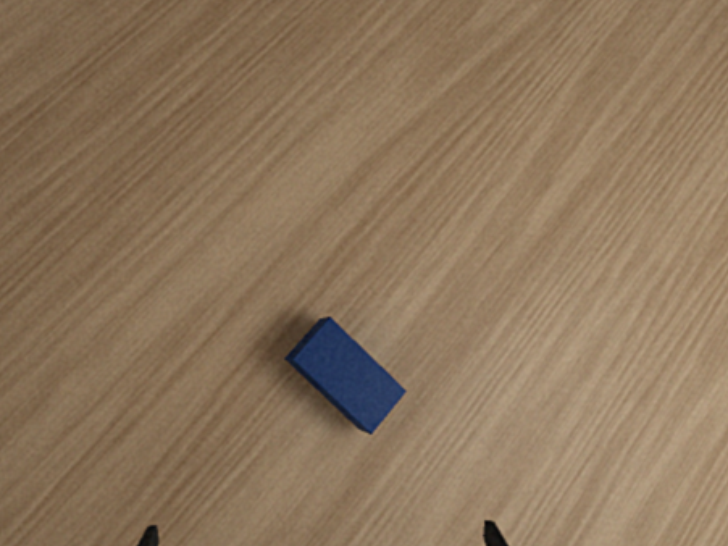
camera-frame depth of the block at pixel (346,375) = 0.294 m
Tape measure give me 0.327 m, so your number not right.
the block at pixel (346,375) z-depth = 0.327 m
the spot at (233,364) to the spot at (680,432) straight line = 0.326 m
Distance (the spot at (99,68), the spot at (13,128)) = 0.06 m
